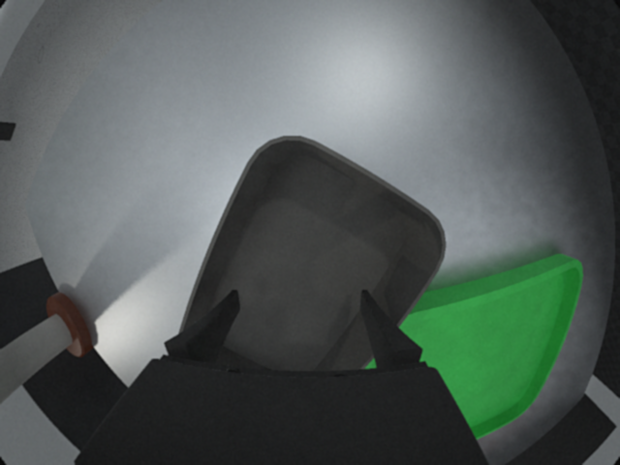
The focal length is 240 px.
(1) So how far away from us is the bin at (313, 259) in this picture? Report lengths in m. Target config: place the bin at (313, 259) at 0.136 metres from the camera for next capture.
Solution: 0.155 metres
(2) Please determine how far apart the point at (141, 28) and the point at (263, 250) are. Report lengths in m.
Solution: 0.242 metres
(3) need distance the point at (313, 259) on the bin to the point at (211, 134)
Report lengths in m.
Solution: 0.11 metres
